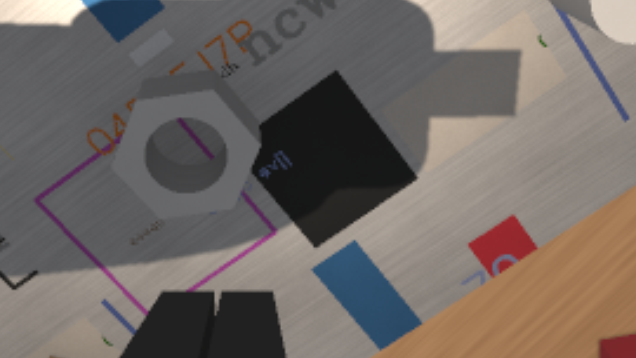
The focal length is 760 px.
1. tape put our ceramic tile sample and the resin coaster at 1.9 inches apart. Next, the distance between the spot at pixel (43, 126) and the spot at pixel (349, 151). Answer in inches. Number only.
3.8
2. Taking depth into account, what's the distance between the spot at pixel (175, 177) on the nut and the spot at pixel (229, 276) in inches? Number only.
1.9
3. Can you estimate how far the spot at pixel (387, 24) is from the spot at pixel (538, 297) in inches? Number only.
4.7
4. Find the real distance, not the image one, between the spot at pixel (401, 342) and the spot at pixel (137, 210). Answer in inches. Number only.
4.2
